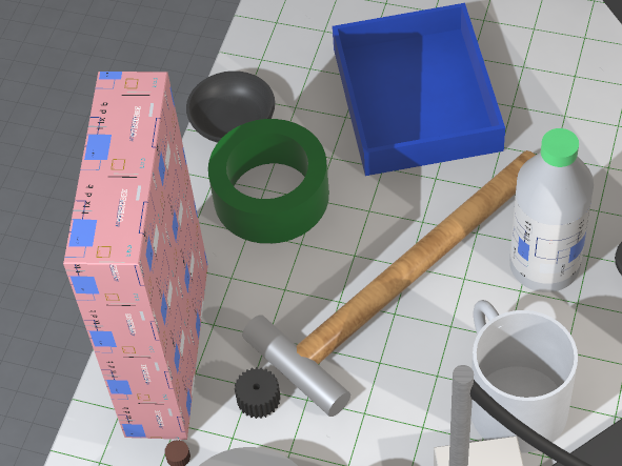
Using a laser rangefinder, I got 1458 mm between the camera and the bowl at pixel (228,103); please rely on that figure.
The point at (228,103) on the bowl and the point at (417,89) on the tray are 181 mm apart.
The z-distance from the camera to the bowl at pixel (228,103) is 1458 mm.
